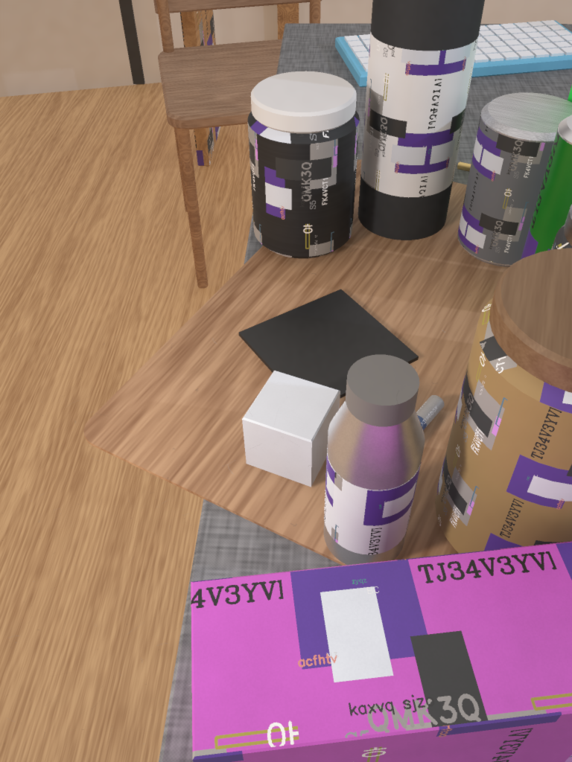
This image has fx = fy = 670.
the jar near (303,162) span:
137 mm.
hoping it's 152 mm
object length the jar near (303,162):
137 mm.
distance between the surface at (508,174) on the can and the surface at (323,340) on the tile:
177 mm.
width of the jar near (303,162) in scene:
79 mm.
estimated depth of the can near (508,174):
476 mm.
